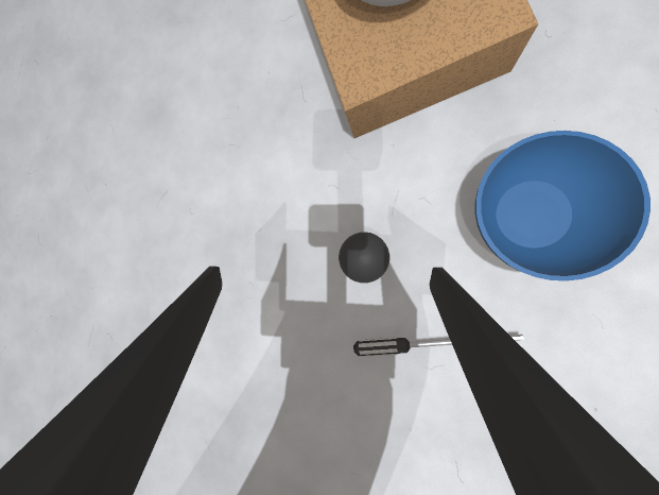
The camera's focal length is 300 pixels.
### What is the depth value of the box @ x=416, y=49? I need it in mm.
204 mm

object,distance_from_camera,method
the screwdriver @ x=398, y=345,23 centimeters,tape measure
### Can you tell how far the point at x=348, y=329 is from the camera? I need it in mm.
251 mm

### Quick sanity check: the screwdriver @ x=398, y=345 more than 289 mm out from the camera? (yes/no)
no

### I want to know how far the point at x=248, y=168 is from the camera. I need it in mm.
282 mm

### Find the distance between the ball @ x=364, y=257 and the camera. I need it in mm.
212 mm

